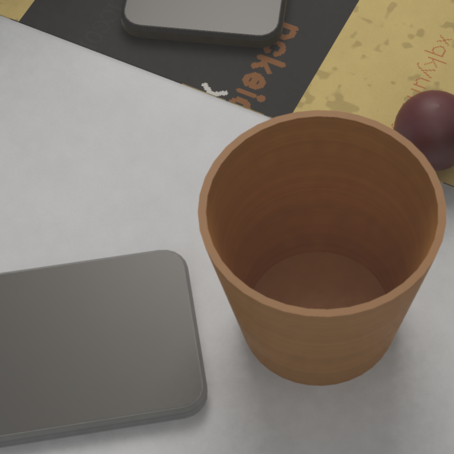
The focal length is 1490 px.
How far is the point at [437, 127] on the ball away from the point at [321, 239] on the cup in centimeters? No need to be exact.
7 cm.

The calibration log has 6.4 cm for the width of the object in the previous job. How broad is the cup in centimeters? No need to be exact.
9 cm.

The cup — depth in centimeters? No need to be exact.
62 cm.

